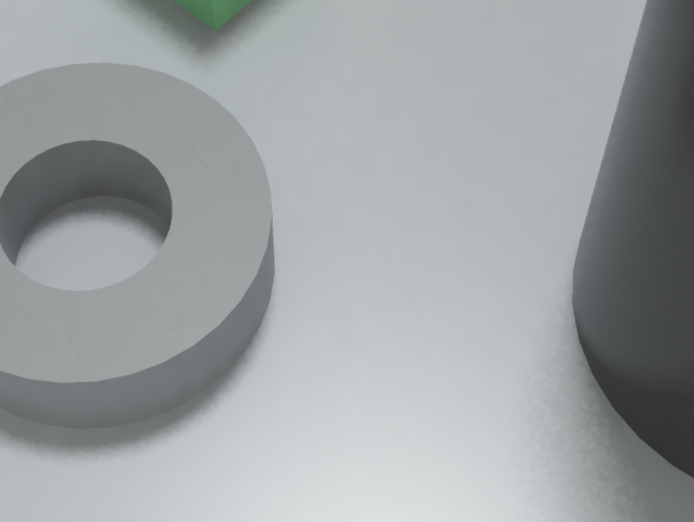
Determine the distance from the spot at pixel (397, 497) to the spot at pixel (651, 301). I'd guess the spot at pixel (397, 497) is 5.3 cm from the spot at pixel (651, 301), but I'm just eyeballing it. 5.7 cm
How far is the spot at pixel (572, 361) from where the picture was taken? 28.2 cm
